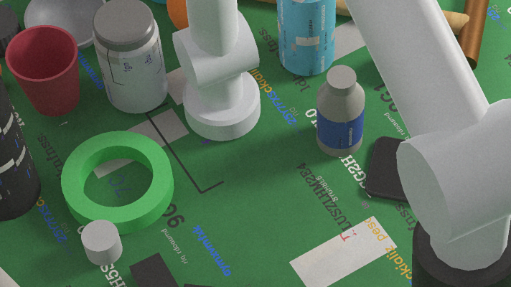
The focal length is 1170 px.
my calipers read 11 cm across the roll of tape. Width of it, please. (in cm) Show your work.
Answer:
Physical size = 11.0 cm (given)
So the width is 11.0 cm.
